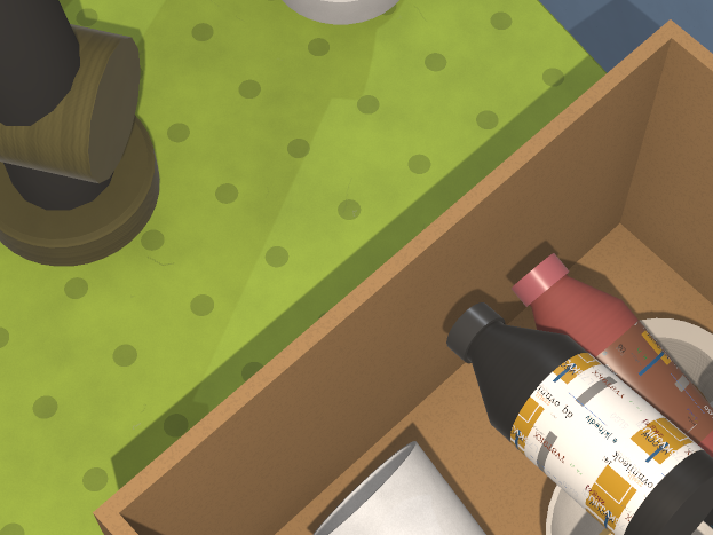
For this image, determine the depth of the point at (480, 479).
Approx. 99.8 centimeters.
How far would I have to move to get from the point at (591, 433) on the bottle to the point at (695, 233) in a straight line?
Approx. 25.7 centimeters.
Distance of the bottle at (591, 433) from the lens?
Approx. 78.4 centimeters.
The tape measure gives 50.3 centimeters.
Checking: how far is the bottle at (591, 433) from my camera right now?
50.3 centimeters.
